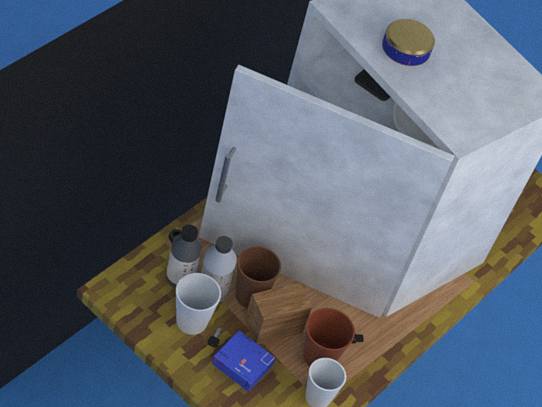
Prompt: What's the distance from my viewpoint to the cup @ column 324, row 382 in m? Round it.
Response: ~2.2 m

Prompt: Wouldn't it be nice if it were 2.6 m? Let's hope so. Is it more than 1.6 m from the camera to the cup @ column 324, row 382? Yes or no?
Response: yes

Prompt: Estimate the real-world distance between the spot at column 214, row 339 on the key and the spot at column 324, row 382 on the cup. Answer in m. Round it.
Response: ~0.2 m

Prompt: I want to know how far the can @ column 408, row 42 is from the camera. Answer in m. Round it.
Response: ~2.1 m

